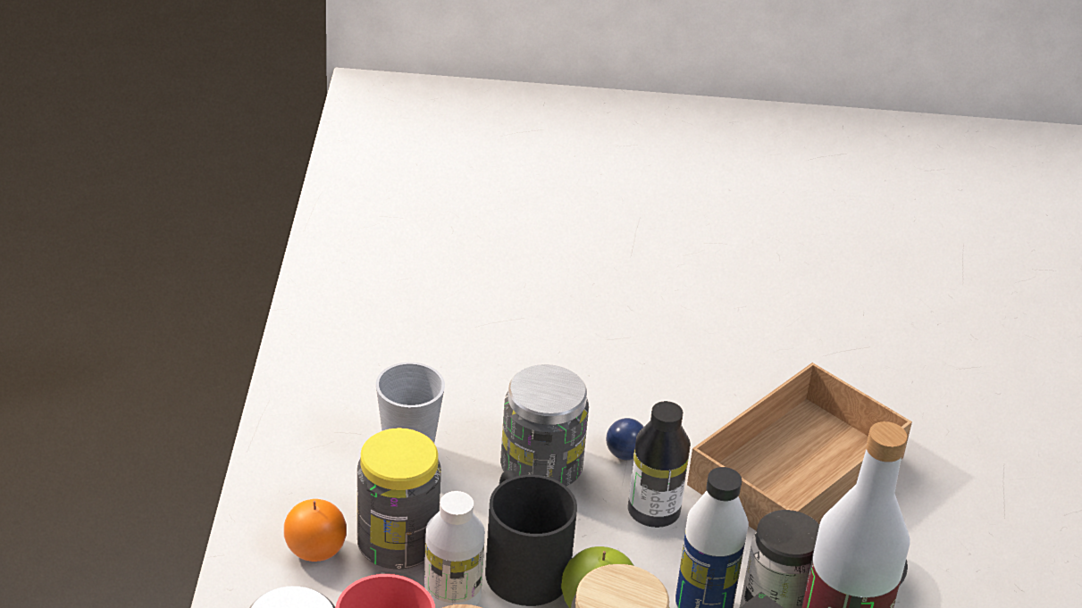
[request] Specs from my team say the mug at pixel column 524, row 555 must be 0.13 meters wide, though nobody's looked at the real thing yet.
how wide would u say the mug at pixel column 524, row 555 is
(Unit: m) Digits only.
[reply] 0.08
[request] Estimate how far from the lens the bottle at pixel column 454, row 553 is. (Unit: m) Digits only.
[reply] 1.76
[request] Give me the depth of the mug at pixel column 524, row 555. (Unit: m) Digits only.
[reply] 1.78
